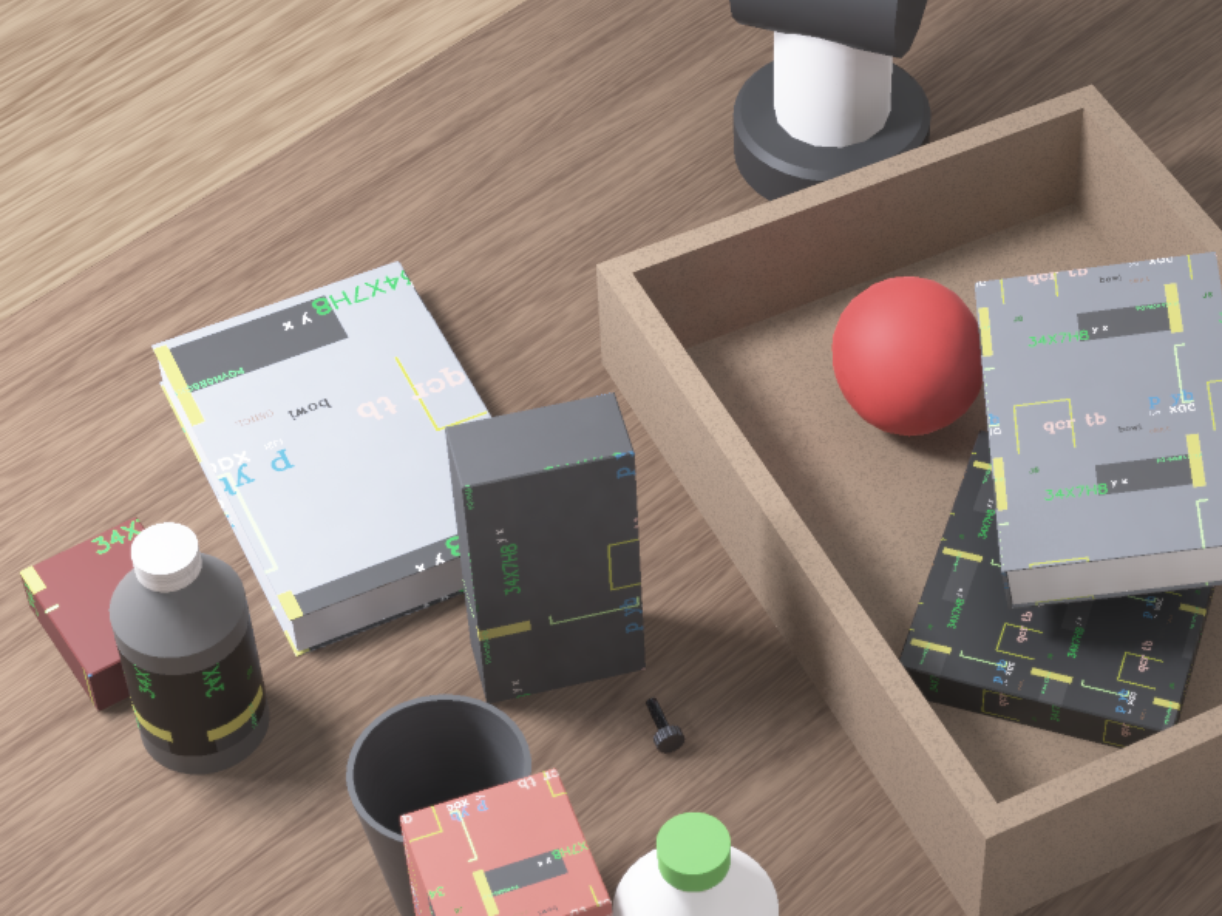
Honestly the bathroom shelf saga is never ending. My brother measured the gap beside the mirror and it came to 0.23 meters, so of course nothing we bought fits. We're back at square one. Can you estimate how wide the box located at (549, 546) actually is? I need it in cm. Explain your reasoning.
Distance ≈ 139.9 cm
Endpoints: (460, 559), (638, 537)
Size in pixels = √((638 - 460)² + (559 - 537)²) = 179 px
Focal length ≈ 3030 px
Actual size = distance · size in pixels / focal length = 139.9 · 179 / 3030 = 8.3 cm
